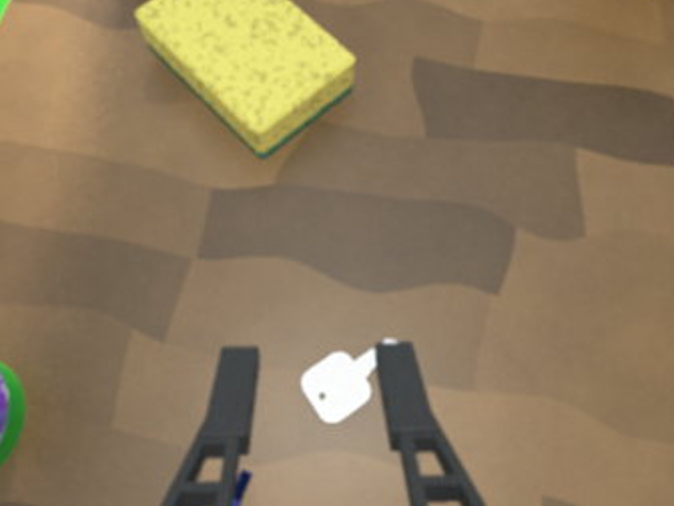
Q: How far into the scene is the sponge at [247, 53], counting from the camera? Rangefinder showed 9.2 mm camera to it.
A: It looks closer to 284 mm, so I'd double-check that 9.2 mm.
